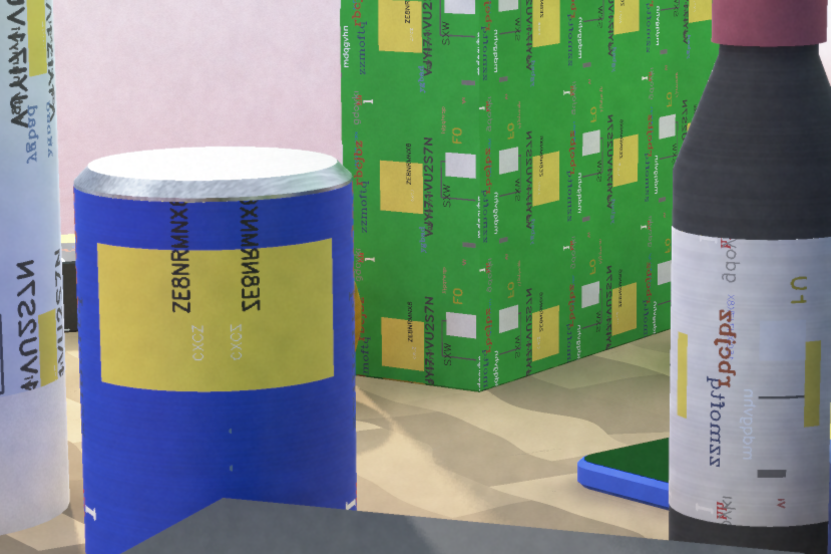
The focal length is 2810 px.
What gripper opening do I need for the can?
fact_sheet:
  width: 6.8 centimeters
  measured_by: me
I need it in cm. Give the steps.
Real span ≈ 6.8 cm, as given
Answer: 6.8 cm
